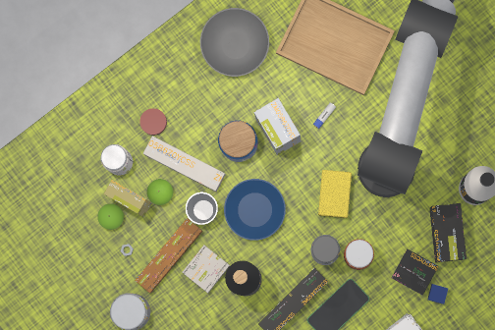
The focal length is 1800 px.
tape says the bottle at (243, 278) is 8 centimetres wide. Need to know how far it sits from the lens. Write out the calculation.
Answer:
Actual size ≈ 8.0 cm (given)
Opposite edges: (227, 270), (259, 286)
Size in the image = √((259 − 227)² + (286 − 270)²) = 36 px
Depth = focal length × actual size ÷ size in the image = 1800 × 8.0 ÷ 36 = 400.0 cm
